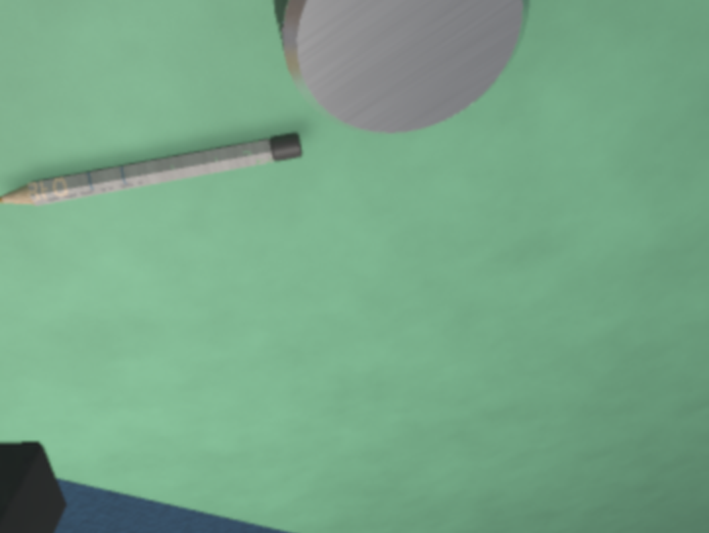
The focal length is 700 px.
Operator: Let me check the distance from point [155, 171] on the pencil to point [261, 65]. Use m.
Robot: 0.062
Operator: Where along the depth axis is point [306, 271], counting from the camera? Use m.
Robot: 0.369
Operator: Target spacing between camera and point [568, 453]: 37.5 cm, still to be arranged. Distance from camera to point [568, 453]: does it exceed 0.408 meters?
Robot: yes
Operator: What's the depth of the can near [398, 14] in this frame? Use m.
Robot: 0.229
